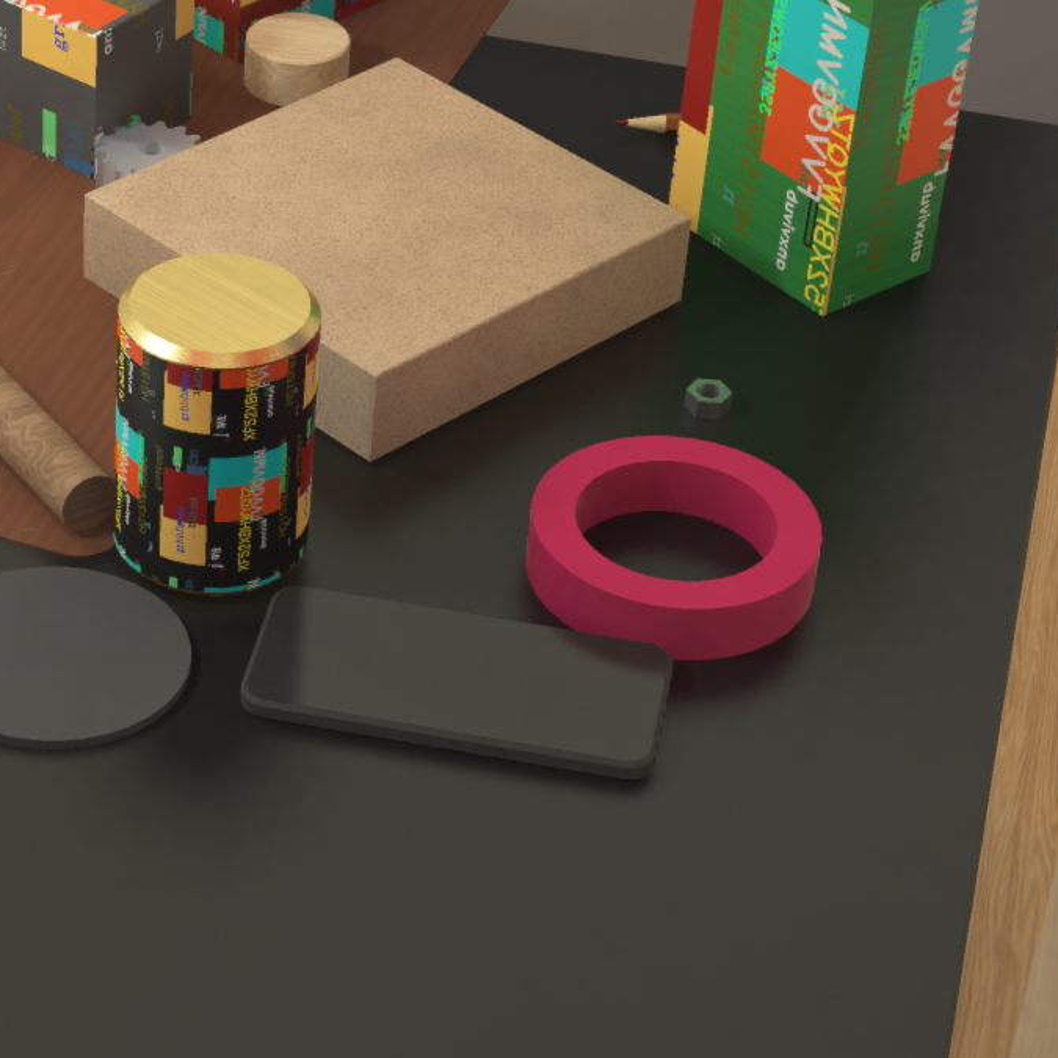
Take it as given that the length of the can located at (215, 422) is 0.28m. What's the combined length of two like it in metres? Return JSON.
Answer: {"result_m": 0.56}
